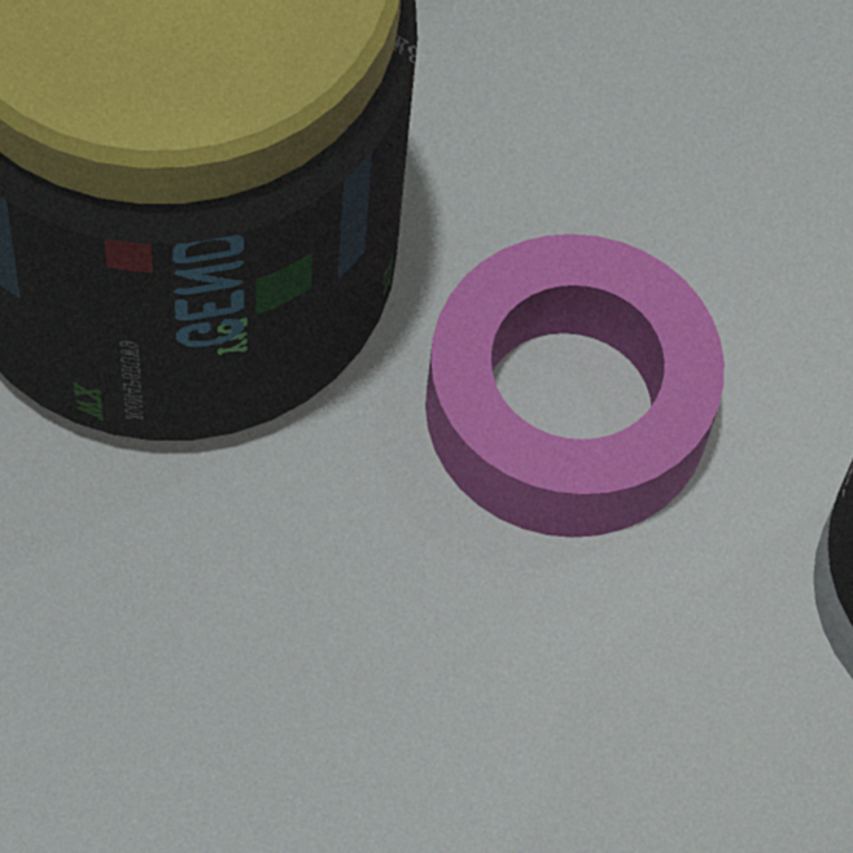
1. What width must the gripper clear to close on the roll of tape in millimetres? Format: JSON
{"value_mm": 53}
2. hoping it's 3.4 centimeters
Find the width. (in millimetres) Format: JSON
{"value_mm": 53}
